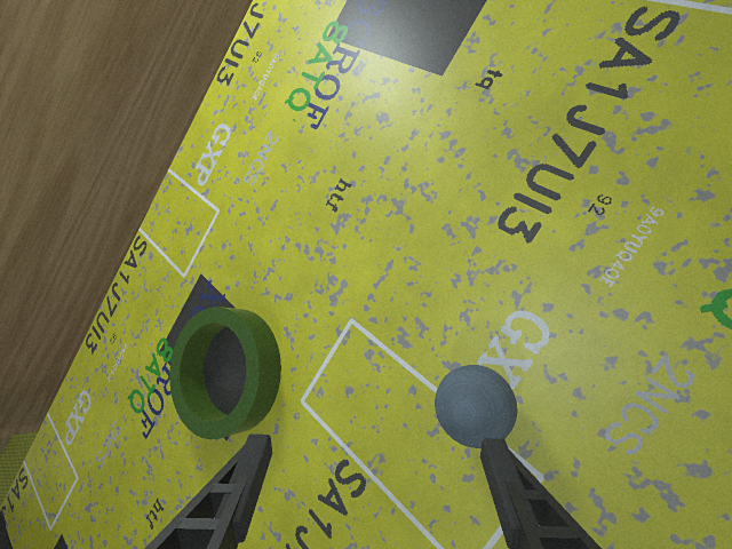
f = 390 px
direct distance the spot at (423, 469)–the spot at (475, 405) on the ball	7.7 cm
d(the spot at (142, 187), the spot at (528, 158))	50.2 cm
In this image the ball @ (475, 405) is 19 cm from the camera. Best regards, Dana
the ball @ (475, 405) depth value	19 cm
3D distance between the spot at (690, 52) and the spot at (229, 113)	35.3 cm
